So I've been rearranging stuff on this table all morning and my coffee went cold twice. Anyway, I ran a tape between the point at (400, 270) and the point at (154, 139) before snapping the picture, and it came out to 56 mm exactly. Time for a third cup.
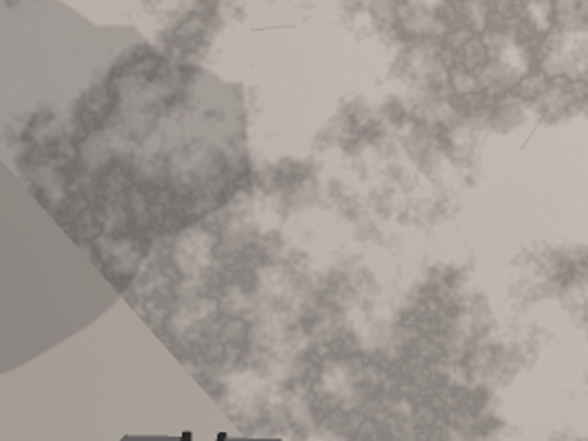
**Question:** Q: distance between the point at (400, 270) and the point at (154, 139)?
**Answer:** 56 mm

